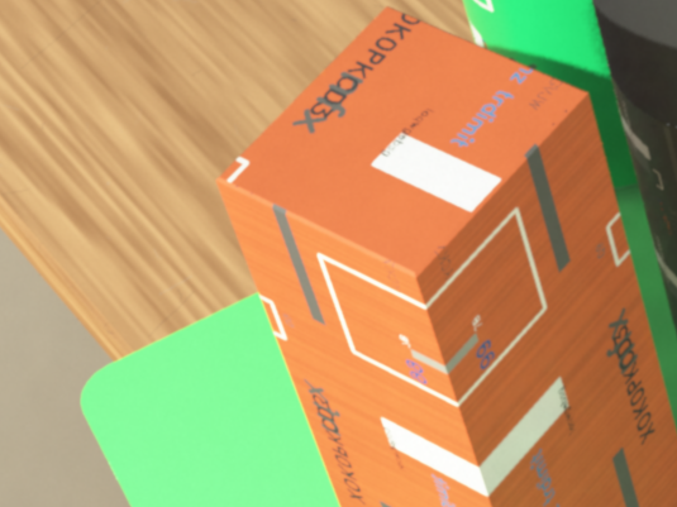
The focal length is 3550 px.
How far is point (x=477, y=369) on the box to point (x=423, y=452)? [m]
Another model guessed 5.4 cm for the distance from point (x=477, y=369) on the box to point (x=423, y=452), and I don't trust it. Approximately 0.042 m
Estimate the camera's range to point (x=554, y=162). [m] Approximately 0.857 m
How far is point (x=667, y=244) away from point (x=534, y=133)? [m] Approximately 0.134 m
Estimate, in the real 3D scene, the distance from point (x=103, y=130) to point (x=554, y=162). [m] Approximately 0.364 m
